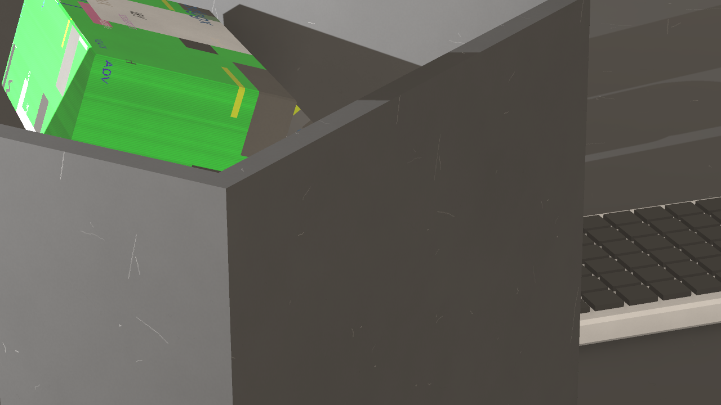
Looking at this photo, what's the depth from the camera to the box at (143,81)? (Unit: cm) 84.6 centimetres
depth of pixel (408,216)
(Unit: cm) 81.2 centimetres
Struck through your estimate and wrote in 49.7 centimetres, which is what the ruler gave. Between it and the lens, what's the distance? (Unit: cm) 49.7 centimetres
